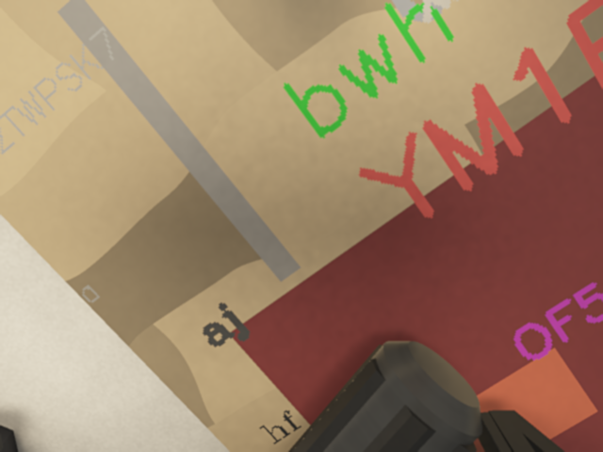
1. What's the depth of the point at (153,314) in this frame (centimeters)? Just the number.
9.2
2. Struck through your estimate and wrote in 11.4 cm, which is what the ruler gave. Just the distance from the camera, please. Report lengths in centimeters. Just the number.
11.4
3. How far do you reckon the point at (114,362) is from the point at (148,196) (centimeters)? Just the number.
4.3
